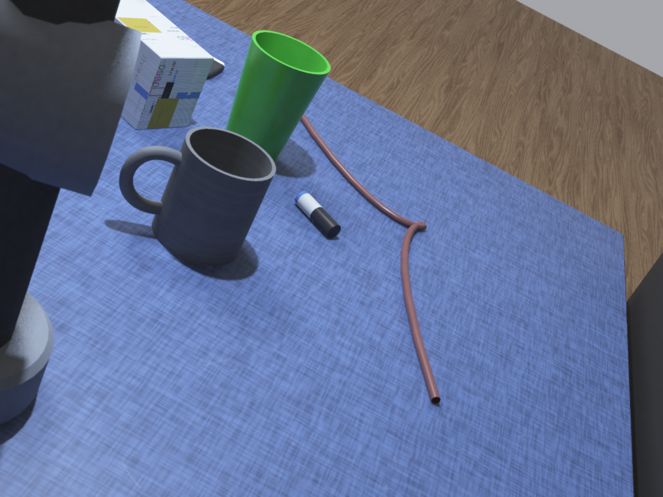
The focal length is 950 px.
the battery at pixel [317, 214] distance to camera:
81 centimetres
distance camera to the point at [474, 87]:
349 centimetres
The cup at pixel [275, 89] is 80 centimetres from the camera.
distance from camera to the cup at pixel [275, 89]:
80 centimetres
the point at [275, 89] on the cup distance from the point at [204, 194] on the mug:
17 centimetres
